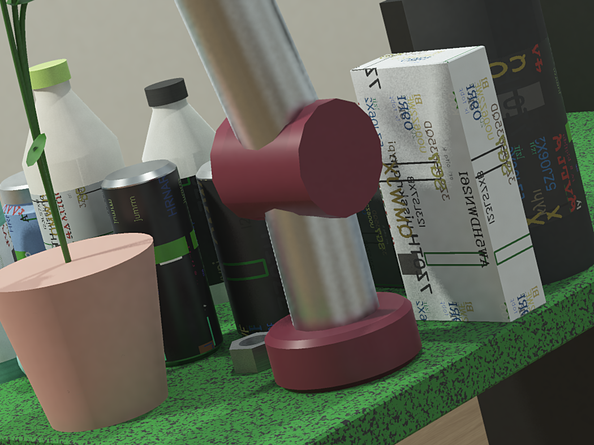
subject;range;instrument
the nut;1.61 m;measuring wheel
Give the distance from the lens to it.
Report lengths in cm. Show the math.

Depth: about 161.0 cm (your figure)
So the depth is 161.0 cm.
